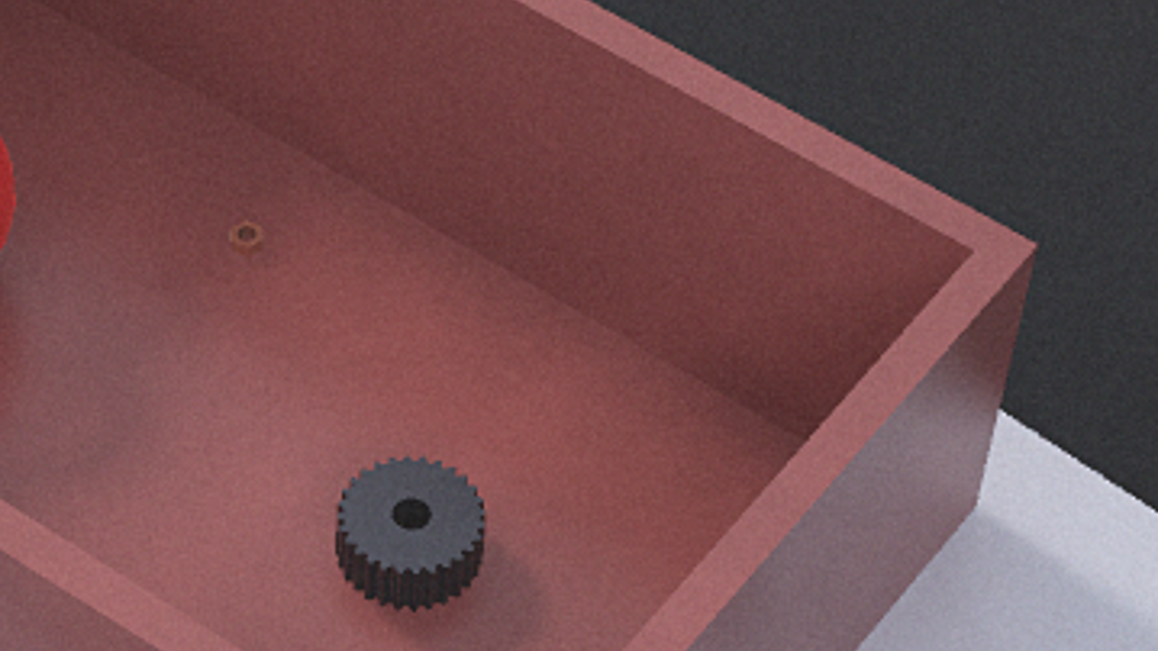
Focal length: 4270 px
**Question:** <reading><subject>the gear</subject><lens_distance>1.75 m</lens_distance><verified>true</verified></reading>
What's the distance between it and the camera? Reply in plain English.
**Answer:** 1.75 m.

